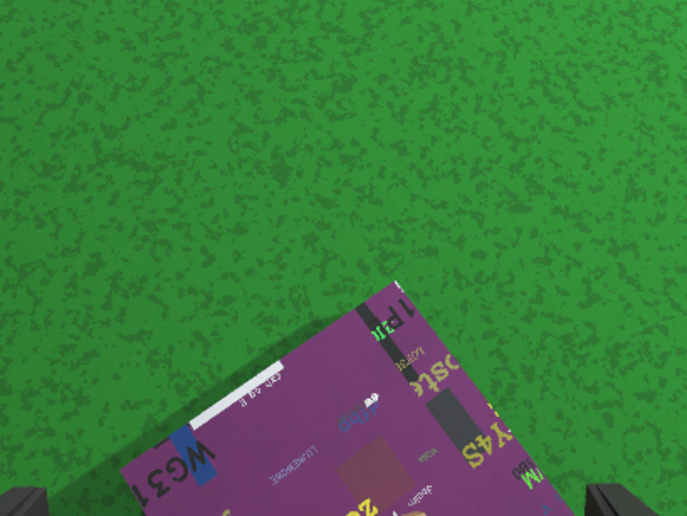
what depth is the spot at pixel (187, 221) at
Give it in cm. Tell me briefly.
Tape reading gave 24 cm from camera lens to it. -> The distance between the lens and the spot at pixel (187, 221) is 24 cm.
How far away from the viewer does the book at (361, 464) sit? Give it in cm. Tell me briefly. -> The book at (361, 464) is at a depth of 19.1 cm.
